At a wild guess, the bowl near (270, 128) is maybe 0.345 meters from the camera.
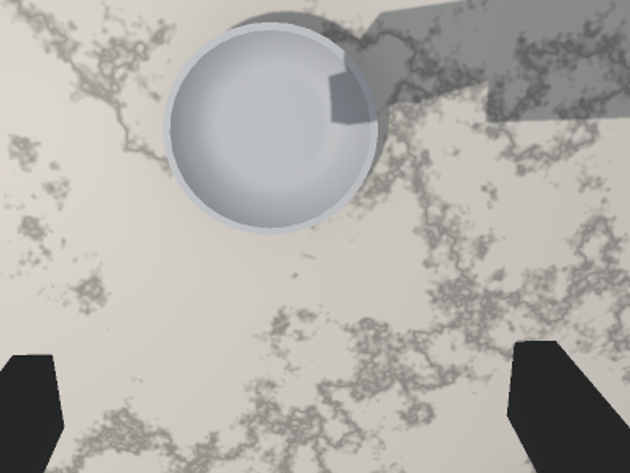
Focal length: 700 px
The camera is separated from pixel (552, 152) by 0.309 meters.
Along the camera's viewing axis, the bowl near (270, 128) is 0.293 meters out.
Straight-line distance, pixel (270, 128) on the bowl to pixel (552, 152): 0.123 meters.
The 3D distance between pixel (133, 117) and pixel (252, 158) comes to 0.054 meters.
